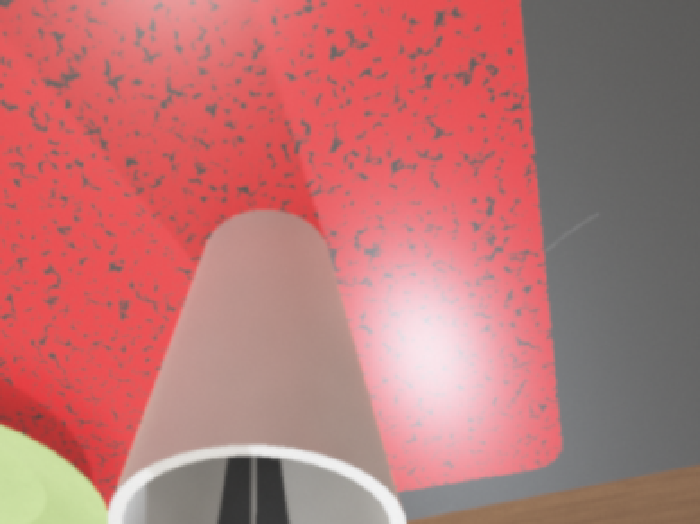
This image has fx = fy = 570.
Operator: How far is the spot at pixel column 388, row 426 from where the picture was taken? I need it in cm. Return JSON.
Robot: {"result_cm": 26.8}
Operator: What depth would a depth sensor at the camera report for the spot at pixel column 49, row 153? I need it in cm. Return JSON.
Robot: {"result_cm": 17}
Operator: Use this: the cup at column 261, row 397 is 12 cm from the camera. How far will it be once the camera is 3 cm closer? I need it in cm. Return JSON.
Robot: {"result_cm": 9}
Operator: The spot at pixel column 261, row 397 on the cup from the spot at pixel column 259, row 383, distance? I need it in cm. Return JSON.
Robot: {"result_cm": 0.4}
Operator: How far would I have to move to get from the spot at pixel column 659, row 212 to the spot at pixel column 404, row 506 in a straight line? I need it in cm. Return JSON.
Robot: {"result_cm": 19.5}
